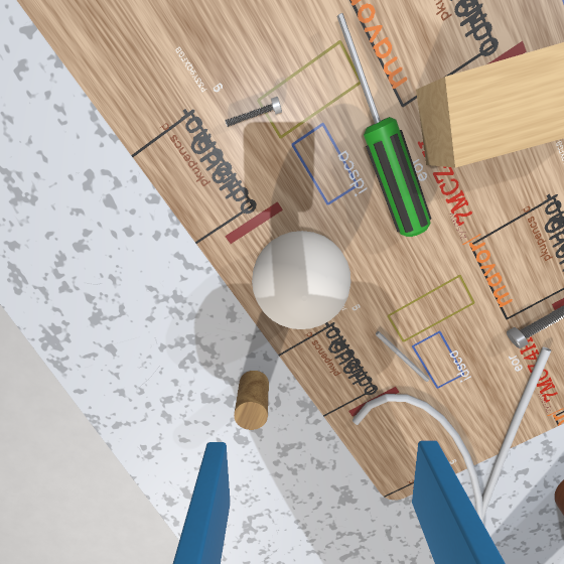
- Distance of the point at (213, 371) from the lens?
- 301 millimeters
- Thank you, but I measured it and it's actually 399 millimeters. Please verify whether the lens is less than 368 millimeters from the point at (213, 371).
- No
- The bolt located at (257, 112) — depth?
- 309 millimeters
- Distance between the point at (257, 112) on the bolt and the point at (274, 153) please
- 36 millimeters
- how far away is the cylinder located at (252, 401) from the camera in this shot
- 350 millimeters
